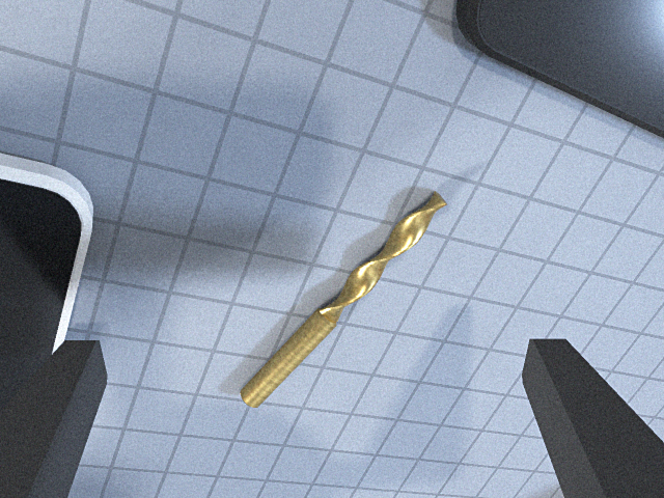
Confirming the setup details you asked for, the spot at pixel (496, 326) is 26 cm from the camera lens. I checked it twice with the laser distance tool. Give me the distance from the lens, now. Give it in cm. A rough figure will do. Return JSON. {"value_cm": 26}
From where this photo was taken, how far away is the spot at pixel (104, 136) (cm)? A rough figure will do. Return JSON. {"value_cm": 18}
